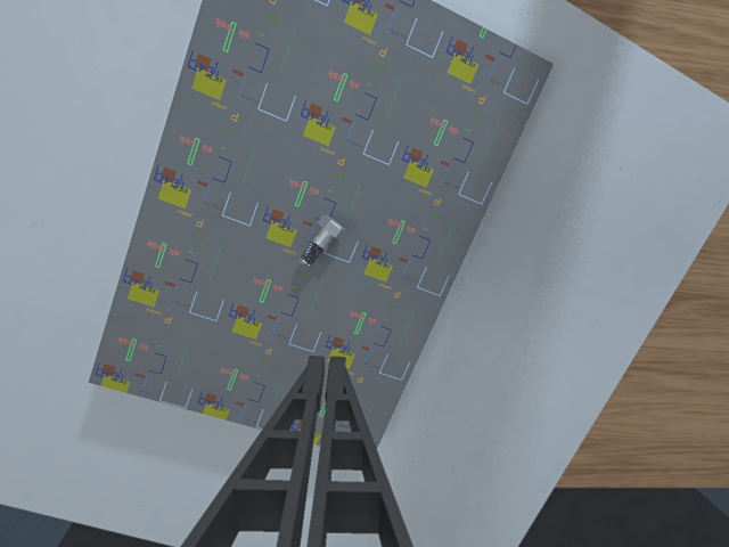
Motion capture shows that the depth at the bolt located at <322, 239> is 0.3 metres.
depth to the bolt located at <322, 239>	0.3 metres.
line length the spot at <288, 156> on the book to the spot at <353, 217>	0.06 metres.
